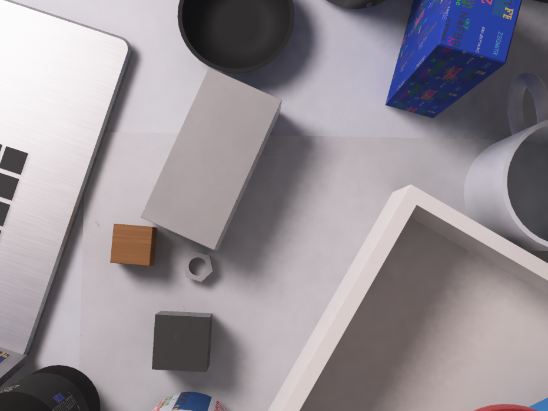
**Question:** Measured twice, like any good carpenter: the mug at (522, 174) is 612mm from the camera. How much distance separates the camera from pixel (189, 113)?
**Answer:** About 566mm

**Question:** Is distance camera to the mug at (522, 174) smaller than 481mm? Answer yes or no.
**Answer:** No

